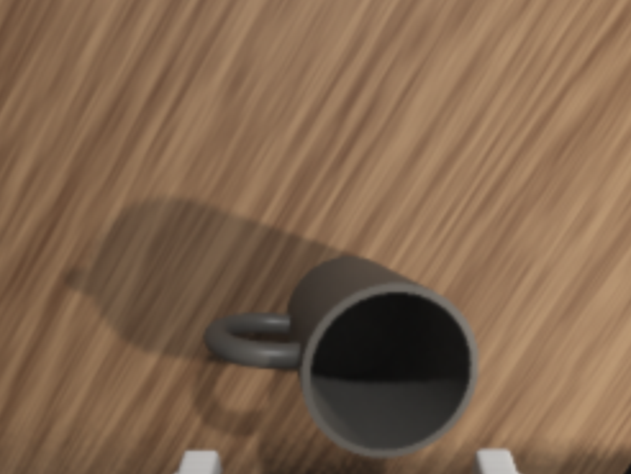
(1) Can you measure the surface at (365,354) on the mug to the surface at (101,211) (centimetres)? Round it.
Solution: 15
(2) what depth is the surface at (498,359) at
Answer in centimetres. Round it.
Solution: 27
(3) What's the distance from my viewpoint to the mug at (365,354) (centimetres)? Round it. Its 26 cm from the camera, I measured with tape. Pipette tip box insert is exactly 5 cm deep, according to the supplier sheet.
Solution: 26
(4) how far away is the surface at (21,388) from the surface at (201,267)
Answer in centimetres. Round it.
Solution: 11
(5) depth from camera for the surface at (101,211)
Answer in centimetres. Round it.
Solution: 25
